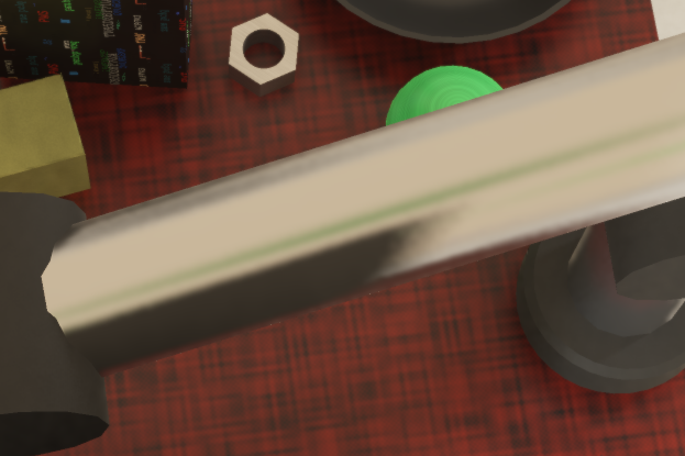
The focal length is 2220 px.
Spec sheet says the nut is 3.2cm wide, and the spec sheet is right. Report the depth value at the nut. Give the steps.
True size = 3.2 cm (from the question)
Endpoints: (230, 51), (296, 58)
Apparent size = √((296 − 230)² + (58 − 51)²) = 66 px
Depth = focal length × true size / apparent size = 2220 × 3.2 / 66 = 107.6 cm
